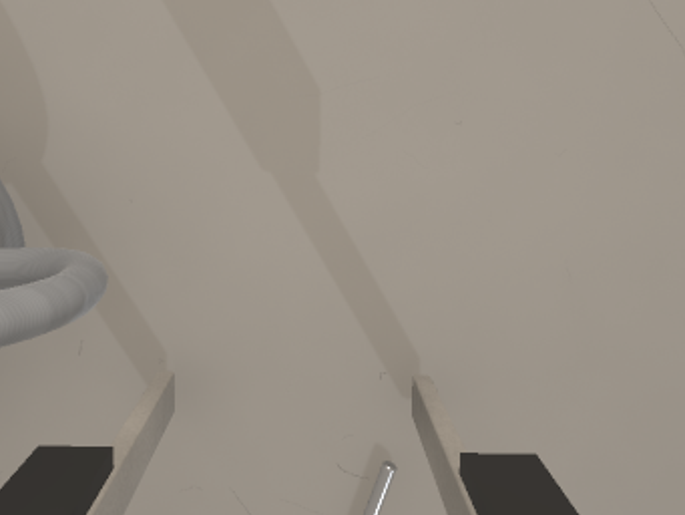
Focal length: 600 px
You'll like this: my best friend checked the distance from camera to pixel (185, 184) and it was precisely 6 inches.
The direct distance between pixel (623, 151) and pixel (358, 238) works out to 3 inches.
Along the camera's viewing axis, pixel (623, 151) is 6 inches out.
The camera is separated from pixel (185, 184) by 6 inches.
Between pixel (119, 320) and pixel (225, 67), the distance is 3 inches.
